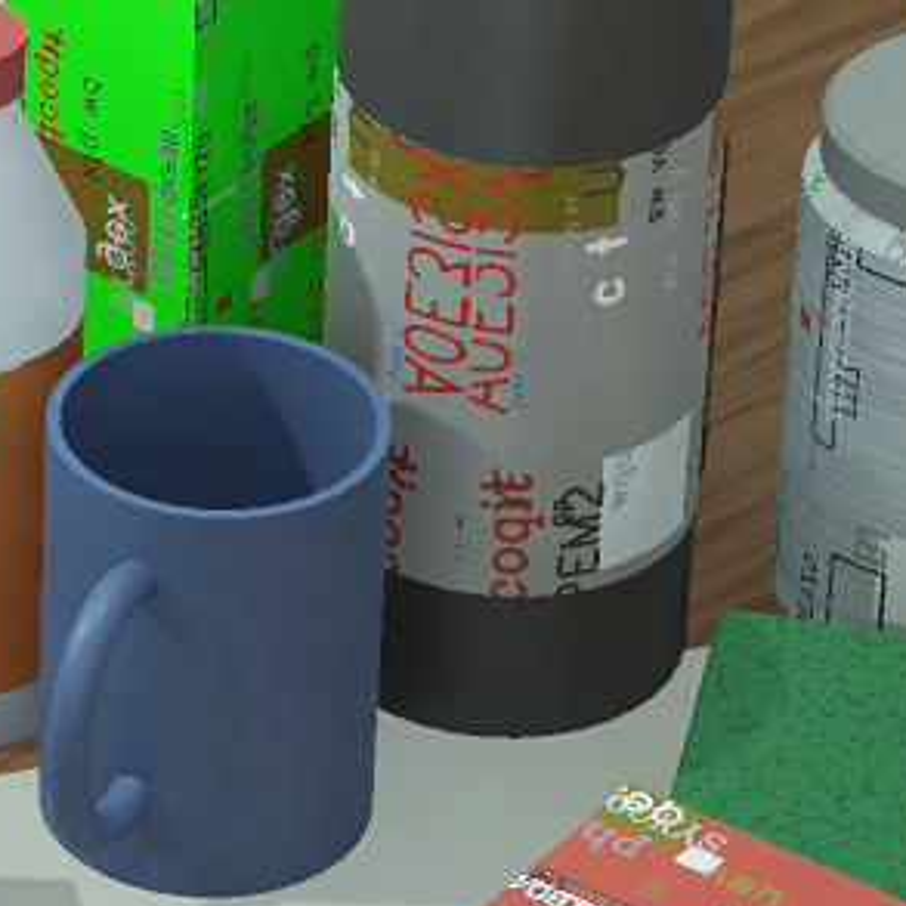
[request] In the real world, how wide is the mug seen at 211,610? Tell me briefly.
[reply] Around 0.07 m, I'd say.
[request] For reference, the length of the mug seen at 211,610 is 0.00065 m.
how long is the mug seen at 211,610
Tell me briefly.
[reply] About 0.13 m, going by the photo. Is 0.00065 m a typo?
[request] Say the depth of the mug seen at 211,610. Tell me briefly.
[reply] 1.85 m.
